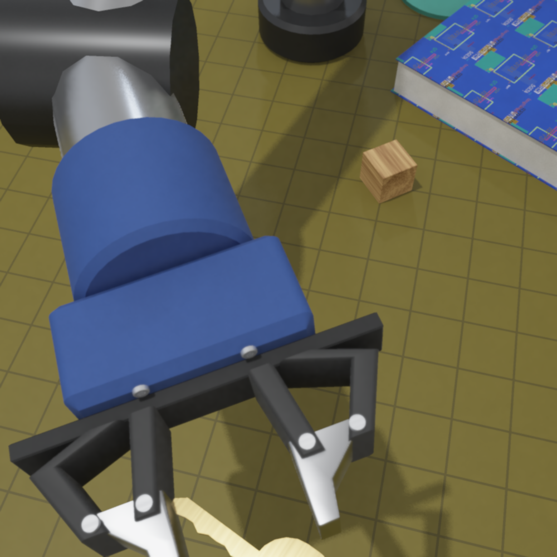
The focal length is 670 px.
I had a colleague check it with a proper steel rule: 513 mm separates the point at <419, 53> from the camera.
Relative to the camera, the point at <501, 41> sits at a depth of 519 mm.
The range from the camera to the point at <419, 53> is 513 mm.
